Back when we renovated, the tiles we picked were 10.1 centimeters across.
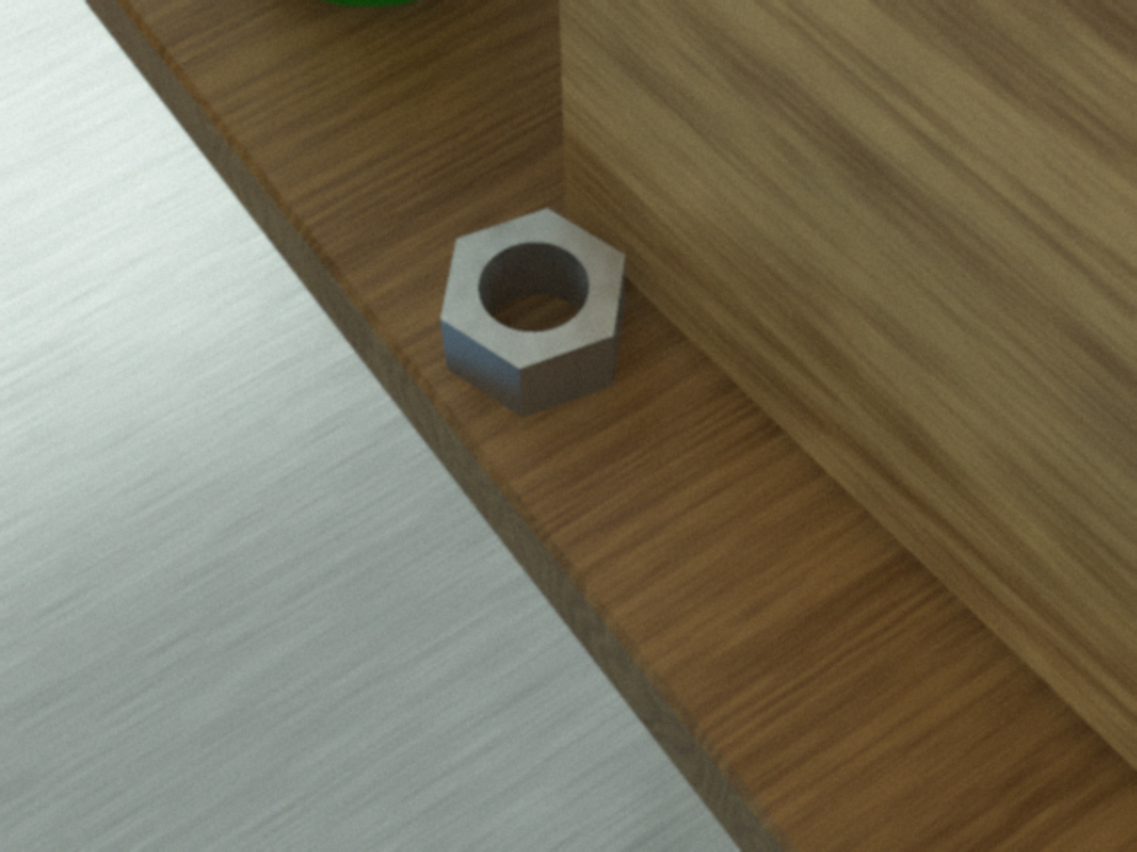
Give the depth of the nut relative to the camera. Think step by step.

True span ≈ 4.0 cm
Edge pixels: (445, 300), (621, 325)
Apparent span = sqrt((621 - 445)^2 + (325 - 300)^2) = 178 px
Focal length ≈ 2070 px
Distance = focal length * true span / apparent span = 2070 * 4.0 / 178 = 46.5 cm
